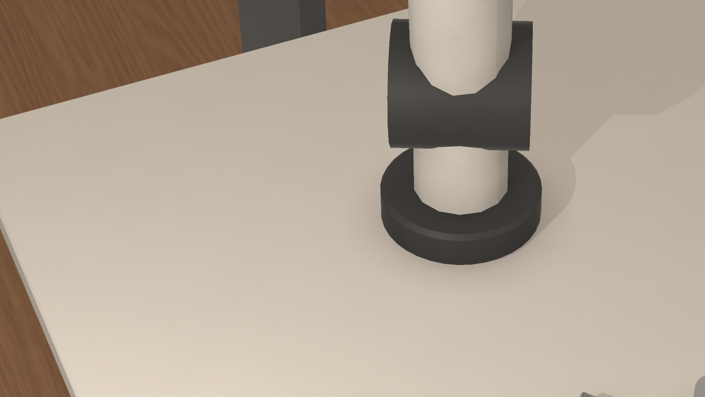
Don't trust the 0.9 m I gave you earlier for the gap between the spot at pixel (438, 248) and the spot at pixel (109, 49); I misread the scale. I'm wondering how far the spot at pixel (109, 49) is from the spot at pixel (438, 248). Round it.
1.7 m or so.

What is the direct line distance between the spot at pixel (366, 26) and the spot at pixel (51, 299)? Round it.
~0.5 m

